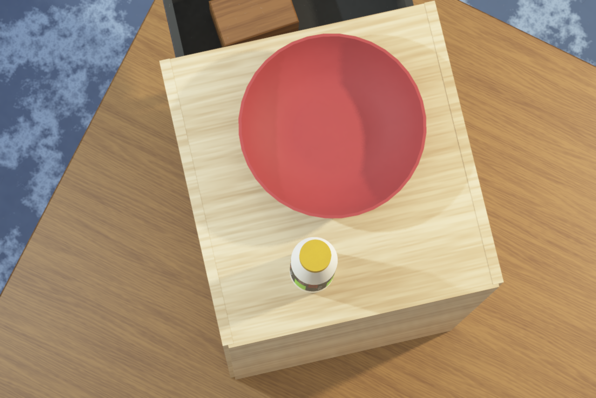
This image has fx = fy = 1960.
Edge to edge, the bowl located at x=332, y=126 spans 0.19 m.
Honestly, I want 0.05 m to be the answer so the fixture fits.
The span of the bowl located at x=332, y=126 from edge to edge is 0.19 m.
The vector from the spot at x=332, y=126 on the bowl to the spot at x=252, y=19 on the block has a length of 0.15 m.
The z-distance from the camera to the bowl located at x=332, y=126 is 1.97 m.
